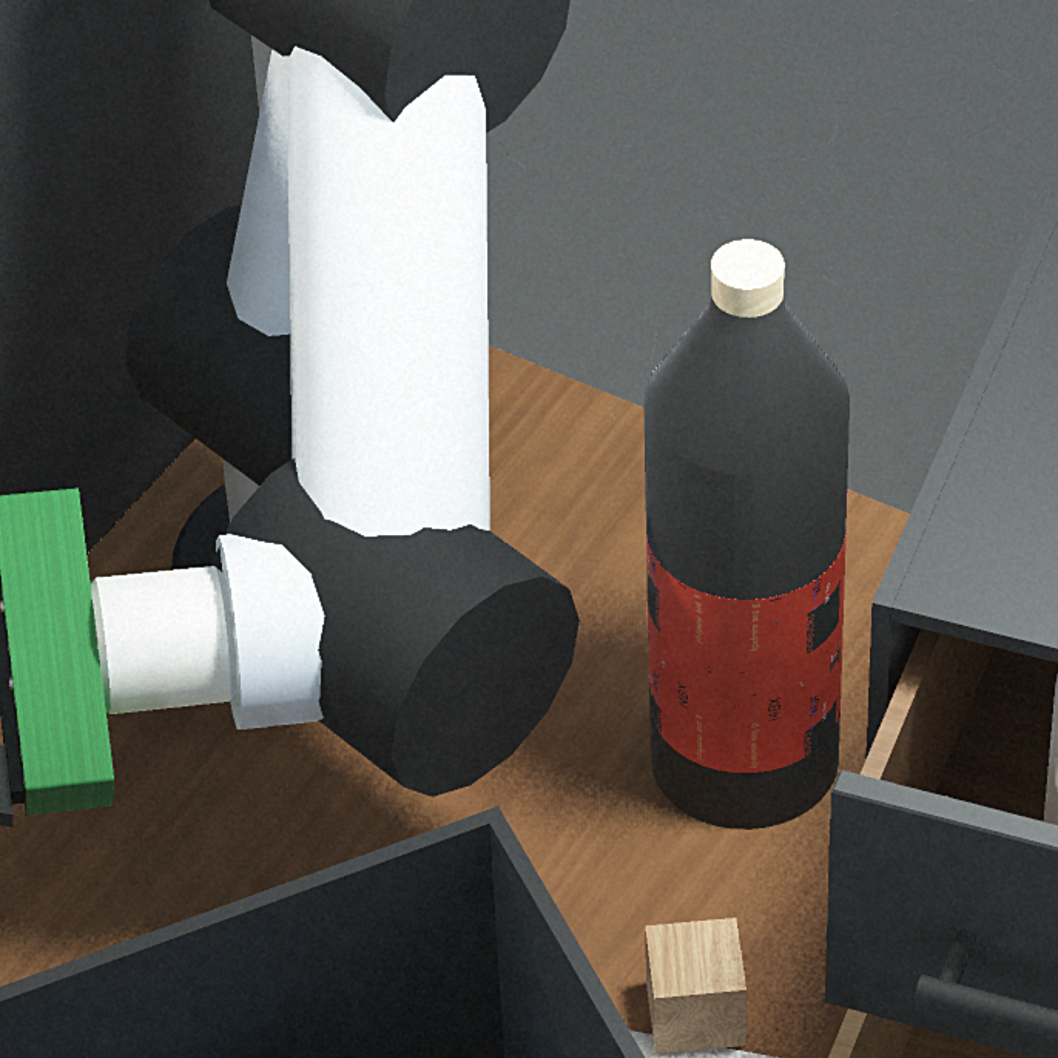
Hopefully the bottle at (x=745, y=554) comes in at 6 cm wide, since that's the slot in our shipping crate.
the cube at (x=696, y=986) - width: 4 cm
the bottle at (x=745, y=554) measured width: 9 cm
